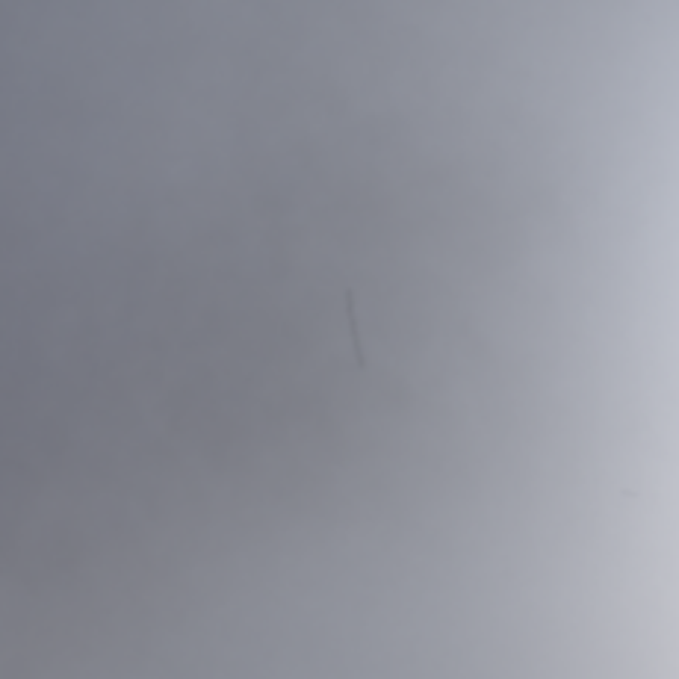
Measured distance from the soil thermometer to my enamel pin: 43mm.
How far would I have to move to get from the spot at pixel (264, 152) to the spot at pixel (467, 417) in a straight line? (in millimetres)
about 59mm
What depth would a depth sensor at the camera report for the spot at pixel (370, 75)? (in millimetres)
about 197mm
